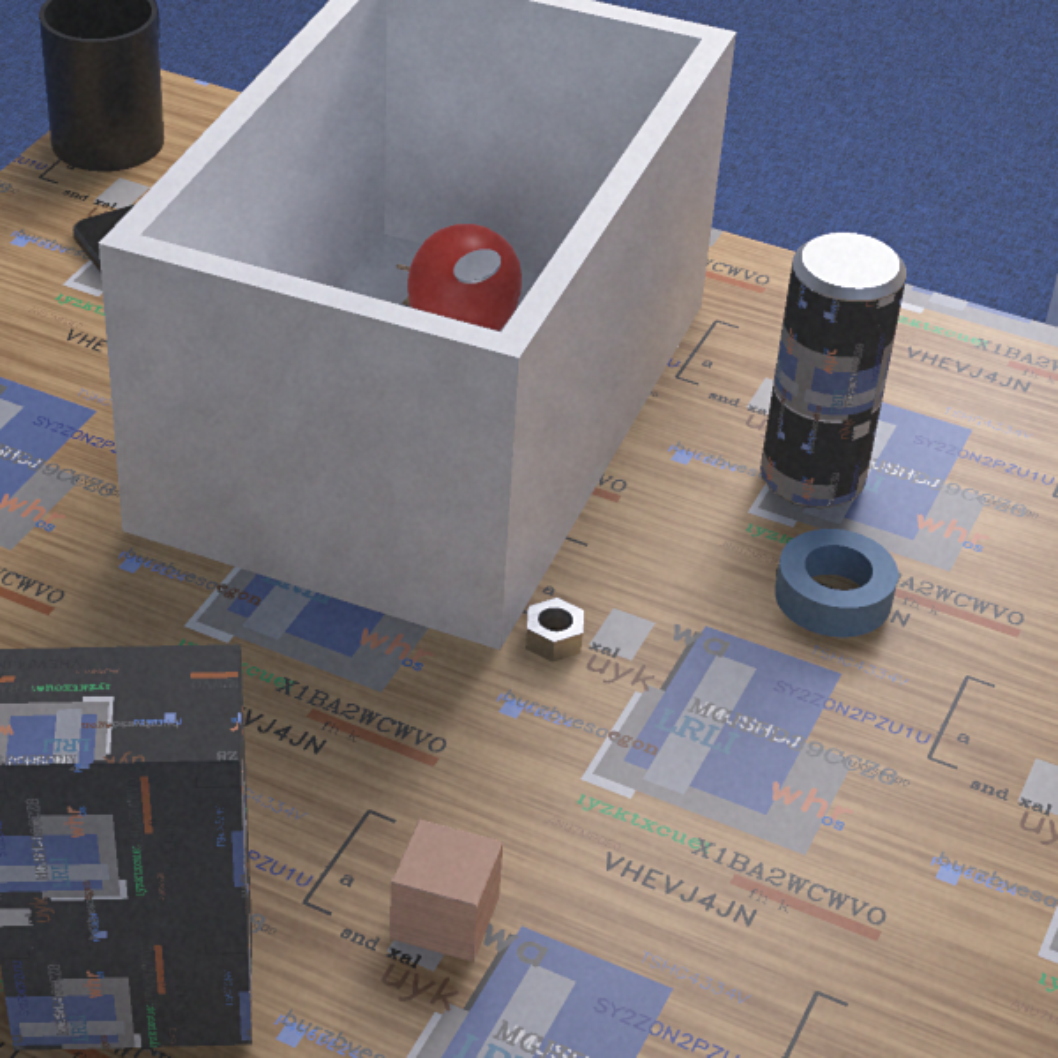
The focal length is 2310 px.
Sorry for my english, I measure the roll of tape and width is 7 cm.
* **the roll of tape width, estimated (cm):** 7
